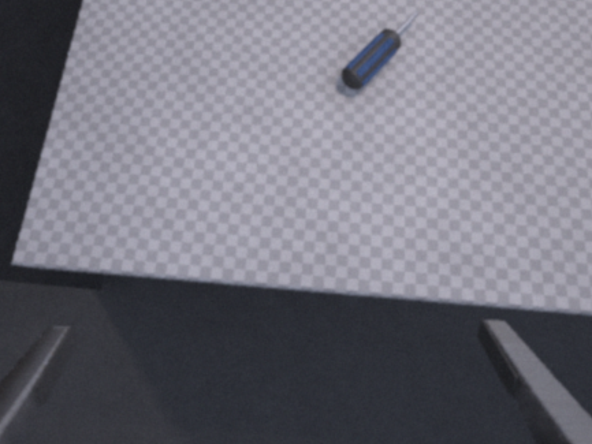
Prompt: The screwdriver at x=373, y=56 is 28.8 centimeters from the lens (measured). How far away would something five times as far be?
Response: 144 centimeters

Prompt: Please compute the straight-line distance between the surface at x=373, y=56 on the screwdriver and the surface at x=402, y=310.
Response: 68.5 centimeters

